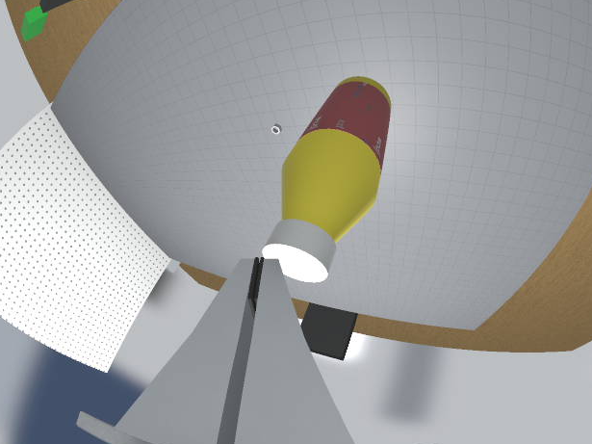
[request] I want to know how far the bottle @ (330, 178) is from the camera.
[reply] 0.106 metres
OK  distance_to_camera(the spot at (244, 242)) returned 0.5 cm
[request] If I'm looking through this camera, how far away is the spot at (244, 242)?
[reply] Roughly 0.496 metres. The 0.5 cm figure must have the wrong number or unit.
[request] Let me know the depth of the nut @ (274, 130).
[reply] 0.249 metres
